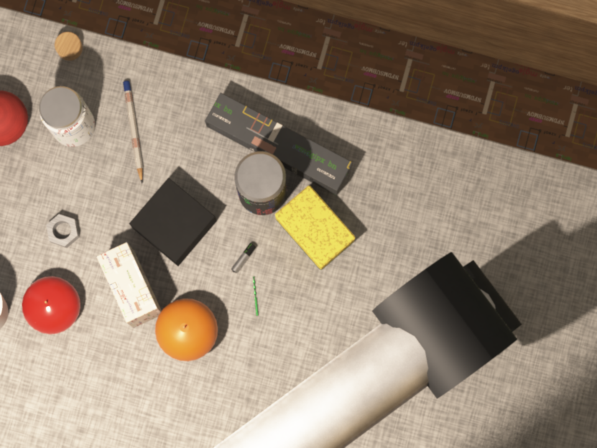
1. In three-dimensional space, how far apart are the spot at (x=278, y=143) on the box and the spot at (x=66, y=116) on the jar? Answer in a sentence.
My estimate is 0.28 metres.
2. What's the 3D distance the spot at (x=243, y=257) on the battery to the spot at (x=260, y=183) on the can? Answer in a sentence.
My estimate is 0.14 metres.
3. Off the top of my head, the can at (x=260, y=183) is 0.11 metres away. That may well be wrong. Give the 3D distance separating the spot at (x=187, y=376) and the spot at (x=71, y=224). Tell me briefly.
0.26 metres
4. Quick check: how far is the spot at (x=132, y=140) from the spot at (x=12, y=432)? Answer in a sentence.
It comes to 0.42 metres.
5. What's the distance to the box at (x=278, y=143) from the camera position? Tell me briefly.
2.12 metres from the camera.
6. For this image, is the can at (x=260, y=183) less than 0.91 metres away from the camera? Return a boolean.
False
